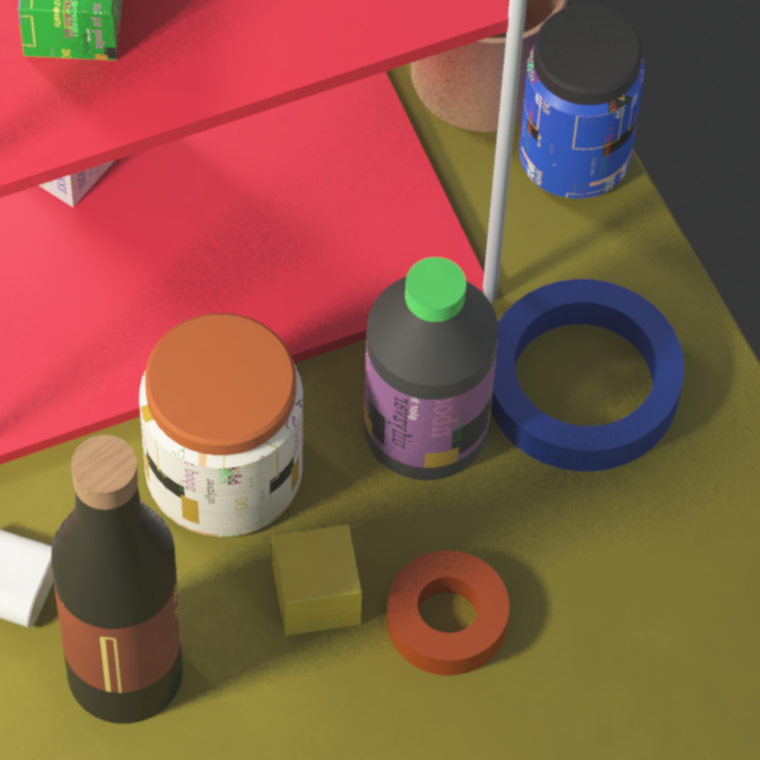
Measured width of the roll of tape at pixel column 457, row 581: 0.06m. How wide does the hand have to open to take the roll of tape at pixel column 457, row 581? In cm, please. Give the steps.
Actual size = 6.0 cm, as given
No estimate is needed, so the answer is 6.0 cm.
